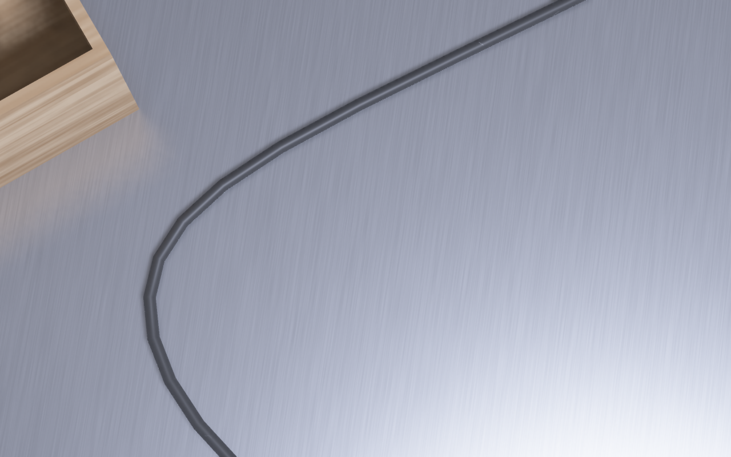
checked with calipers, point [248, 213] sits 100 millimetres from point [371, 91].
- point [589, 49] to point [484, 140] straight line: 83 millimetres
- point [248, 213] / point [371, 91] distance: 100 millimetres
